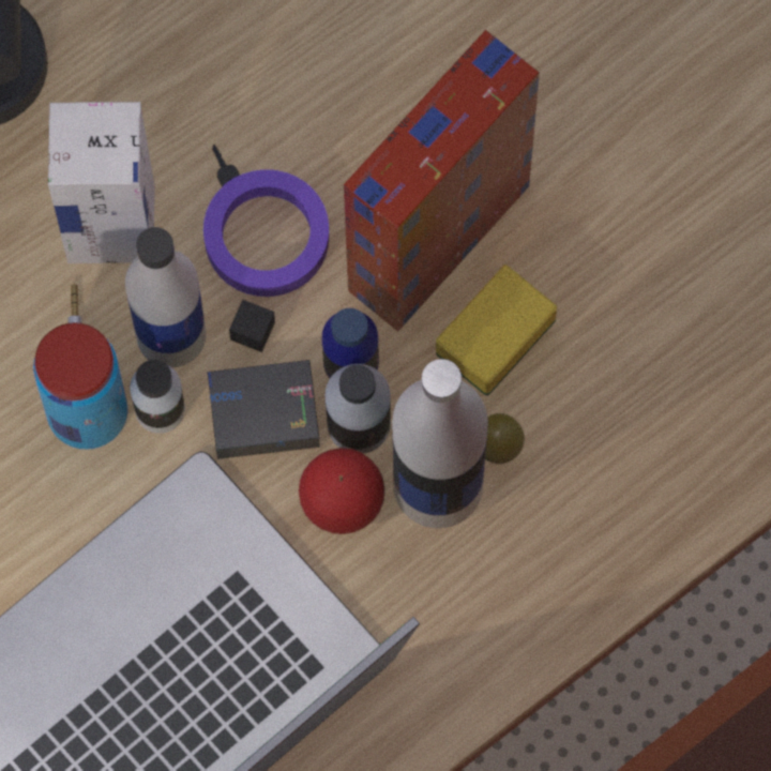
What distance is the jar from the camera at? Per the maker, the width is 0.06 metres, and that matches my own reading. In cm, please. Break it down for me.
Actual size = 6.0 cm (given)
Edge pixels: (40, 395), (120, 375)
Size in pixels = sqrt((120 - 40)^2 + (395 - 375)^2) = 82 px
Focal length: about 3900 px
Distance = focal length * actual size / size in pixels = 3900 * 6.0 / 82 = 285.4 cm
